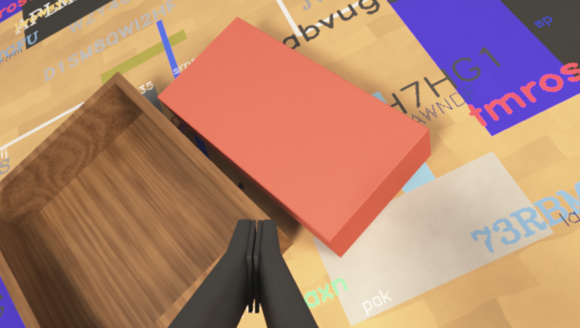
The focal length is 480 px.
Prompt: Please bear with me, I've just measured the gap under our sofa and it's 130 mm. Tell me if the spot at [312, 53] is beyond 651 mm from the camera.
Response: nope

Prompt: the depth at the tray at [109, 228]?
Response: Around 352 mm.

